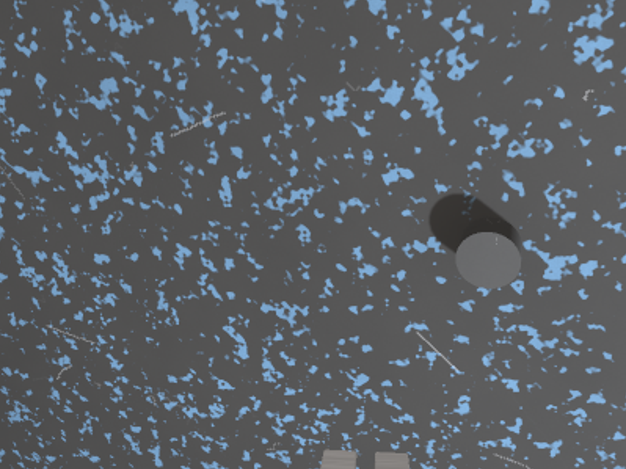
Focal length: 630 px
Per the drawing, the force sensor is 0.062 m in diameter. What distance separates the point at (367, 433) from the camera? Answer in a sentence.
In camera coordinates, the point at (367, 433) has a depth of 0.264 m.
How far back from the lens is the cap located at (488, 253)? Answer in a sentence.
The cap located at (488, 253) has a depth from the camera of 0.198 m.
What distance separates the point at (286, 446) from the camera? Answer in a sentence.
The point at (286, 446) sits 0.282 m from the camera.
